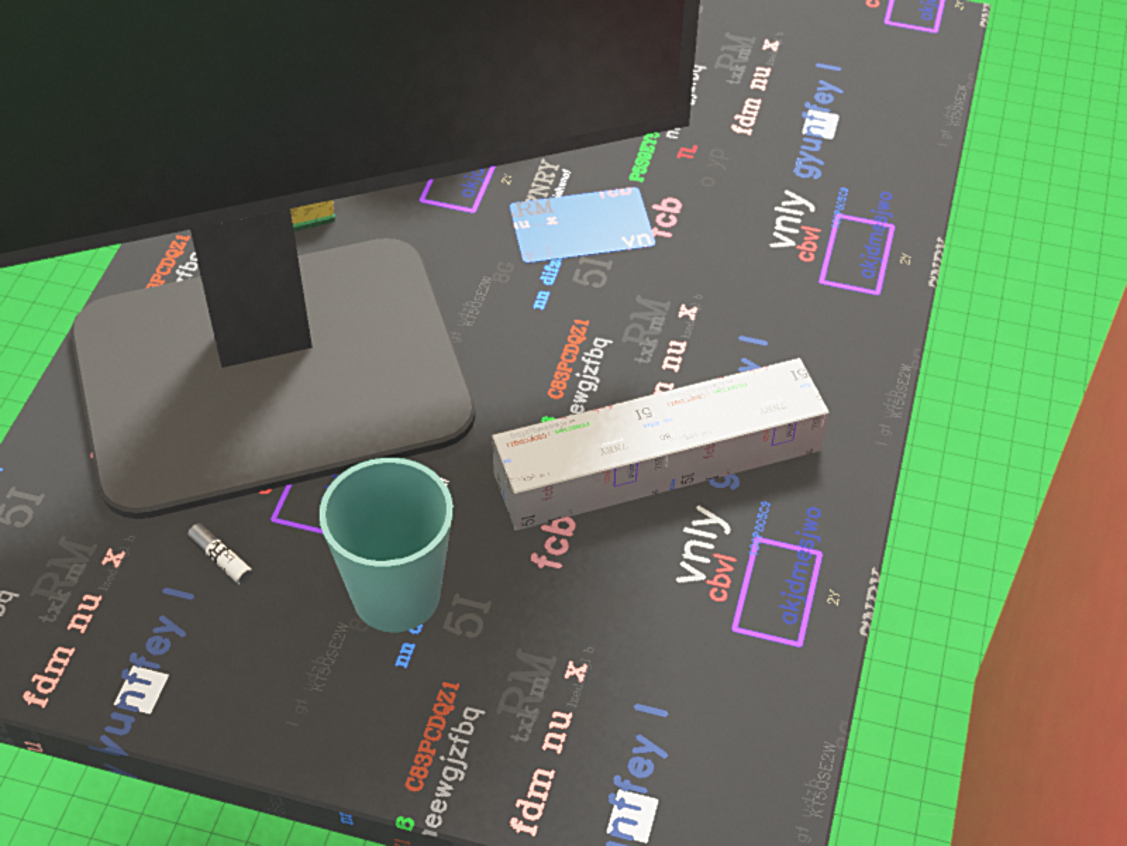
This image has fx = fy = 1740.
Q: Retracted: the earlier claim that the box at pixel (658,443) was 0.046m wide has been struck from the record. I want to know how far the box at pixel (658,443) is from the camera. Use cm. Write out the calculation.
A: Real span: about 5.4 cm
Endpoints: (649, 396), (672, 488)
Apparent span = sqrt((672 - 649)^2 + (488 - 396)^2) = 95 px
Depth = focal length * real span / apparent span = 1740 * 5.4 / 95 = 98.9 cm
